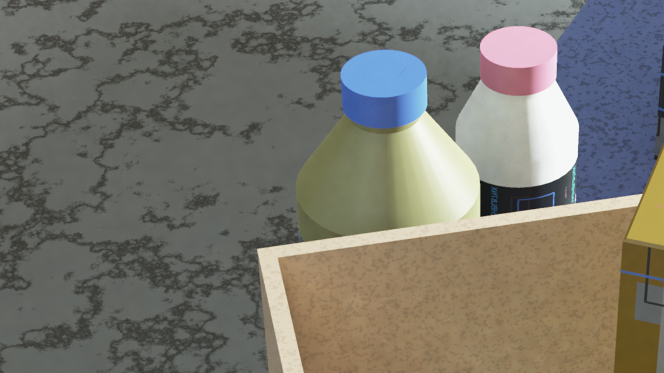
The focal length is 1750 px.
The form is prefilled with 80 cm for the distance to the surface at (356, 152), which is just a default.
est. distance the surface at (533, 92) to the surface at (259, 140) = 134 cm
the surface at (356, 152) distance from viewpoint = 61.4 cm
